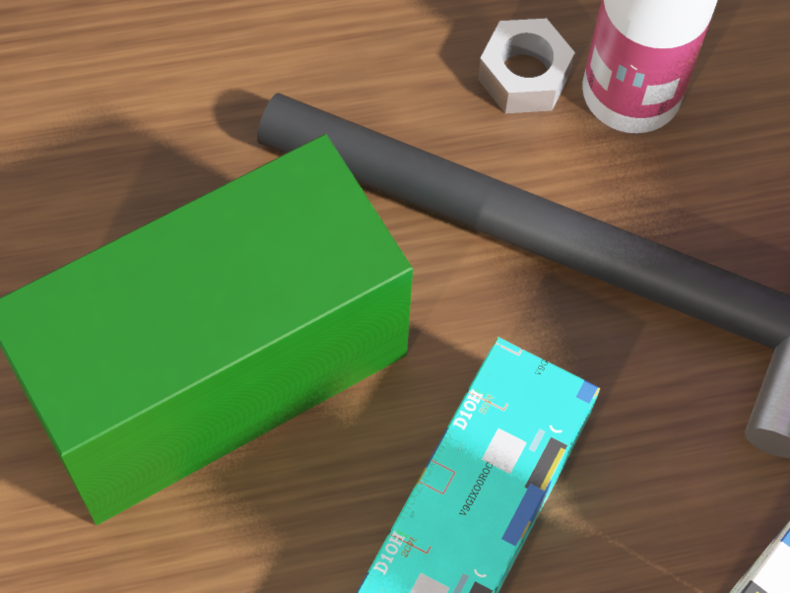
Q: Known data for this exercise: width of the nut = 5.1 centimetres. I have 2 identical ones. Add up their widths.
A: 10.2 centimetres
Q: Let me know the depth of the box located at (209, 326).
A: 85.5 centimetres
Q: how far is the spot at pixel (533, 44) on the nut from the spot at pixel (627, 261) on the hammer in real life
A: 15.6 centimetres
